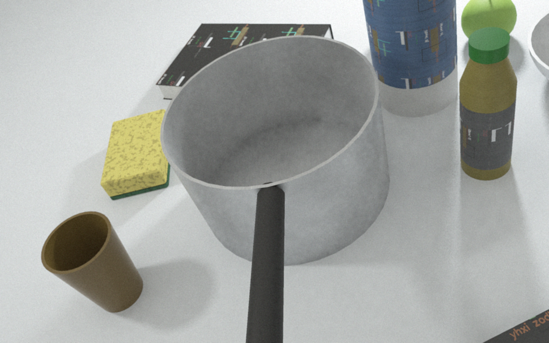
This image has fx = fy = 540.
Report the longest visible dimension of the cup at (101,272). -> Maybe 99 millimeters.
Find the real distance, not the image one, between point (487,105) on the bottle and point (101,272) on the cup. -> 350 millimeters
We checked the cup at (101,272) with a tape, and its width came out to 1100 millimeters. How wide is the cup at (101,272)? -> 1100 millimeters can't be right. It looks like about 59 millimeters.
